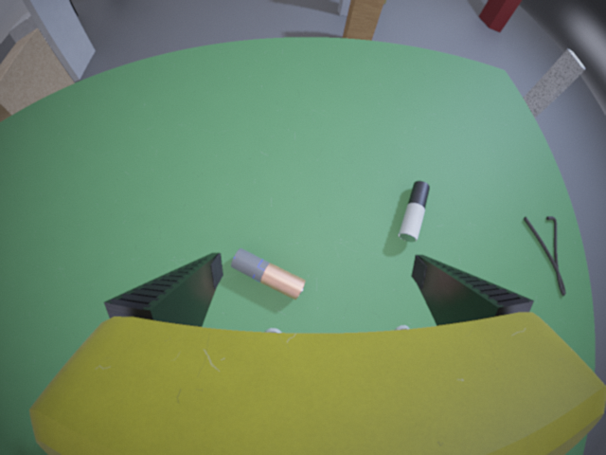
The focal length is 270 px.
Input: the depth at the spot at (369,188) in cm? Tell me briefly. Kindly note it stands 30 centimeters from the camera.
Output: According to the information above, 30 centimeters.
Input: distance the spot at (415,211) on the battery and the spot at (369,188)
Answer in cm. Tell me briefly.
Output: Straight line: 6 centimeters.
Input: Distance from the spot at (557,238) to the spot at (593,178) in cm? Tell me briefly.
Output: I get 224.7 centimeters.
